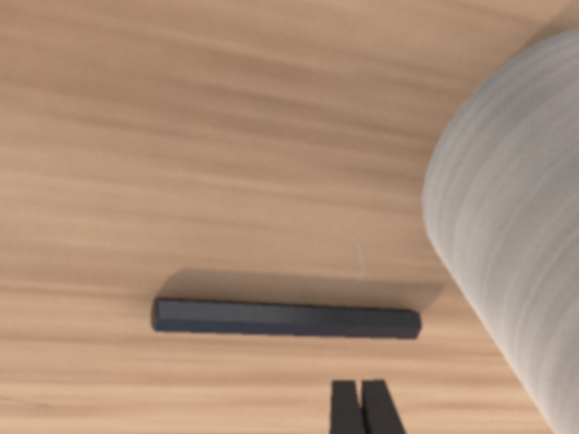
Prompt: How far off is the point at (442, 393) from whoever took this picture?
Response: 9.1 in

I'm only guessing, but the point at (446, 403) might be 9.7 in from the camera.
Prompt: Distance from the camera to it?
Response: 9.3 in

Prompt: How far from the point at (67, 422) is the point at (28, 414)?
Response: 0.4 in

